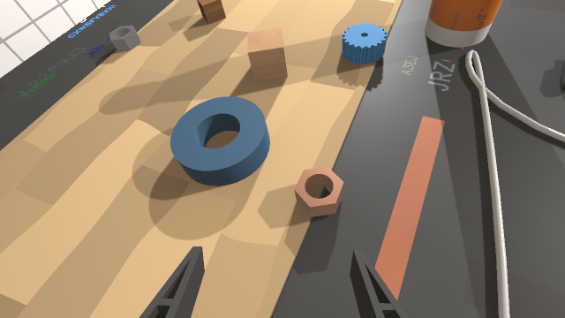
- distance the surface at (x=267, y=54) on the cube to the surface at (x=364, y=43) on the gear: 81 mm
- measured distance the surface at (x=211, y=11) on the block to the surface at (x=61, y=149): 198 mm
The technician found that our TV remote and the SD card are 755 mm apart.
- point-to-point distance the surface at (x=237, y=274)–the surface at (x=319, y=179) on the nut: 73 mm
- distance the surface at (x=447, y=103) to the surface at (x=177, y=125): 198 mm
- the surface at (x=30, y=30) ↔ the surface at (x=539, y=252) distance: 720 mm
